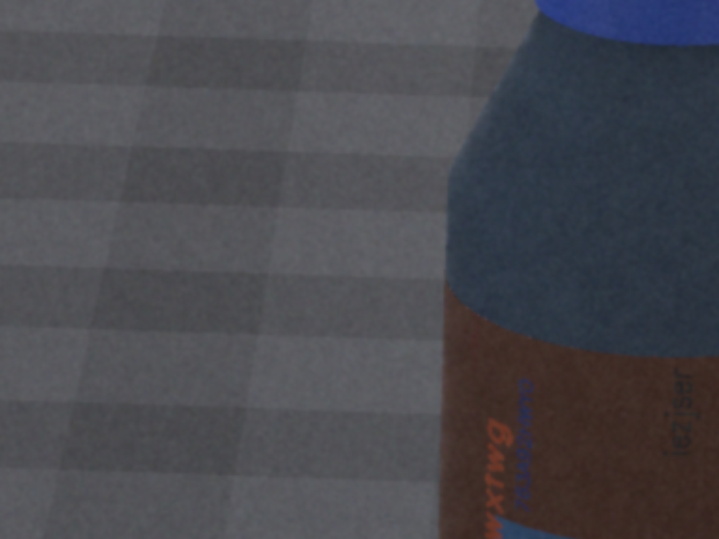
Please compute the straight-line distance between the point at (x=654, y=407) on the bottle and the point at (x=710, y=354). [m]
0.009 meters
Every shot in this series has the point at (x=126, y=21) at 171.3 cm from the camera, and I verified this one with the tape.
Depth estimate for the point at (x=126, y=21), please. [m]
1.713 meters
